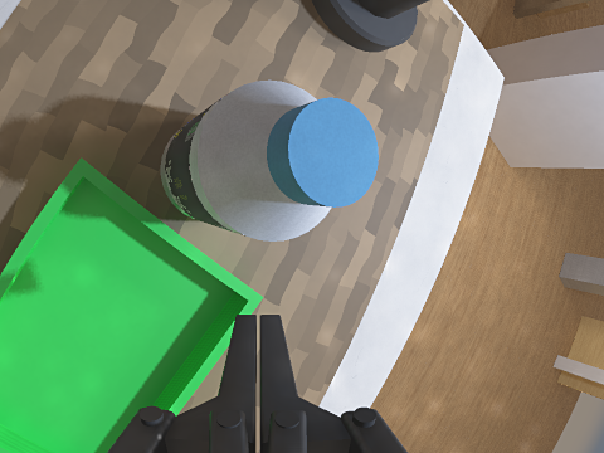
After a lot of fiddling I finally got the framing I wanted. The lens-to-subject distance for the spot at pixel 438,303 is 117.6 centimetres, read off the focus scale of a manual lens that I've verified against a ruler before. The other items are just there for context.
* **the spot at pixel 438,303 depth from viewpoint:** 117.6 centimetres
